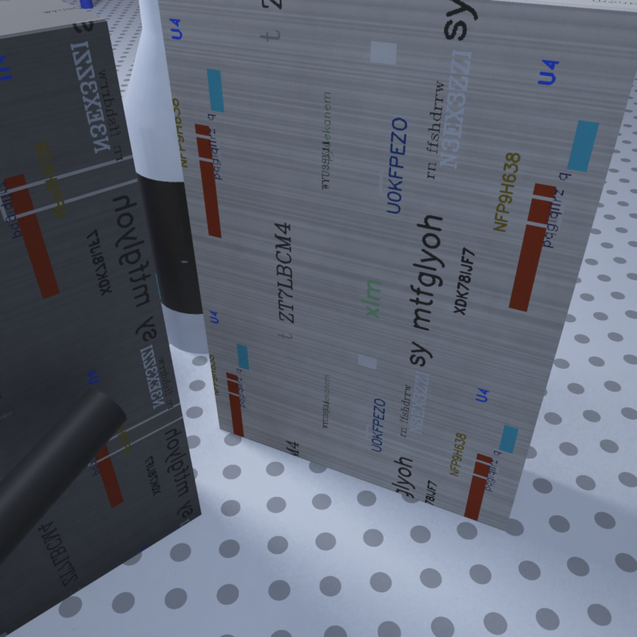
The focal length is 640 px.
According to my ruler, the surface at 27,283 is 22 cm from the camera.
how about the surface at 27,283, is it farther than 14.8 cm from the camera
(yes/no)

yes

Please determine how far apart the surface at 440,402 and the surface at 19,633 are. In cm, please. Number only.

22.2

